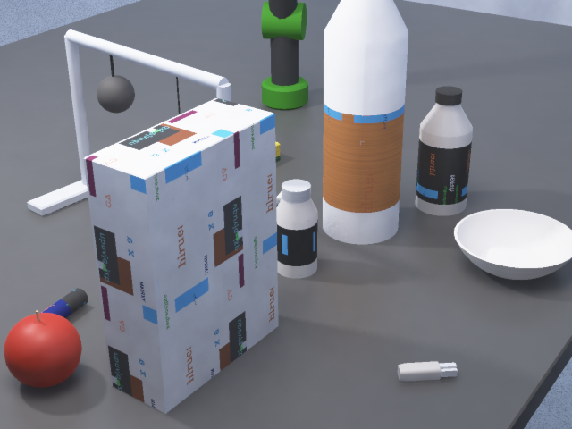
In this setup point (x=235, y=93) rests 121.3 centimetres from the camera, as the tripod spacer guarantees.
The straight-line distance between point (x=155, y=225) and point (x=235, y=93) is 65.3 centimetres.
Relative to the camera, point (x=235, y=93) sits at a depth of 121.3 centimetres.
